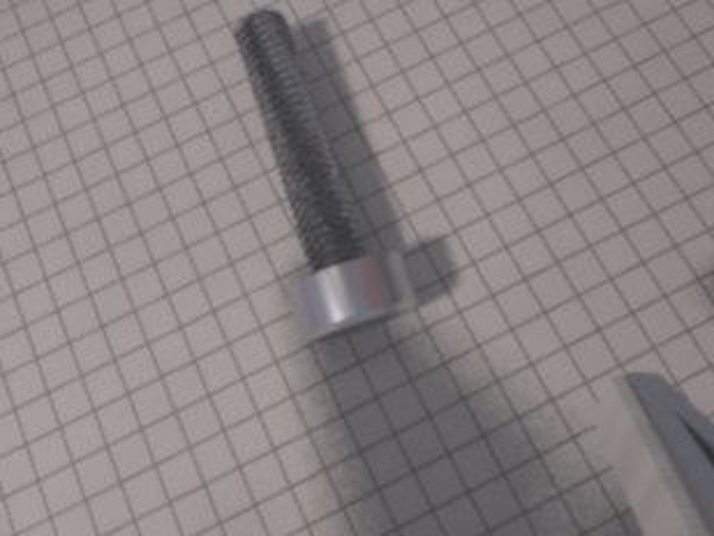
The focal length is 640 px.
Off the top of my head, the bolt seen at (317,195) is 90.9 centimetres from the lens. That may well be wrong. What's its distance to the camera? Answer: Approximately 15.8 centimetres.
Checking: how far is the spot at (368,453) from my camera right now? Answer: Approximately 16.9 centimetres.
